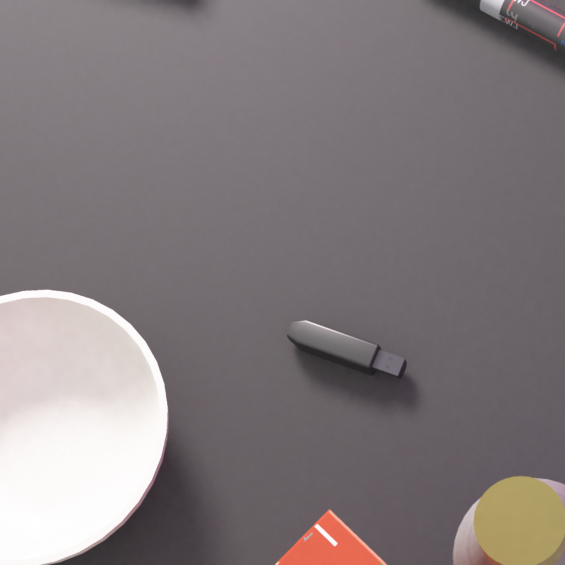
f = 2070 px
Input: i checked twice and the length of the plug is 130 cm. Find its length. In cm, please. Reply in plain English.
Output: It looks closer to 5.2 cm, so I'd double-check that 130 cm.
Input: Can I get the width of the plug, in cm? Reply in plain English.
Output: That'd be about 1.3 cm.
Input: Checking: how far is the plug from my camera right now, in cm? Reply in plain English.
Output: Estimated at 85.3 cm.
